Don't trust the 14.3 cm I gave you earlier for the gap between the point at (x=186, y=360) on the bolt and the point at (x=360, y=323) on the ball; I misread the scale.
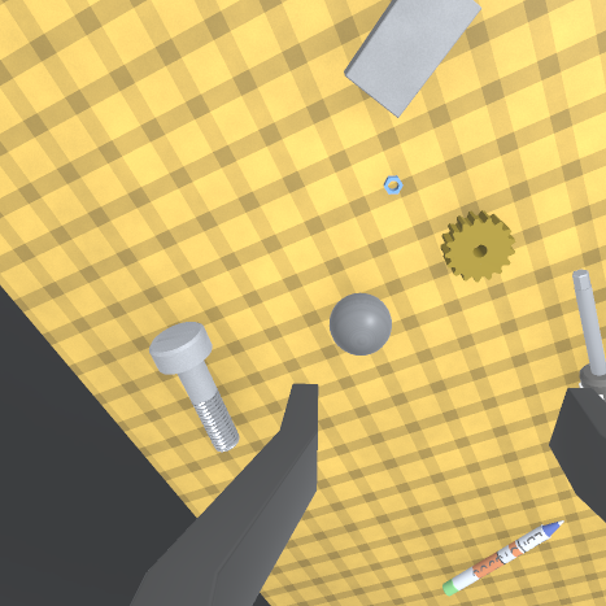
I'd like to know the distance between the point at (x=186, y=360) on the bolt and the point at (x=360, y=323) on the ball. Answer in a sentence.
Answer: I'd say 11.2 cm.
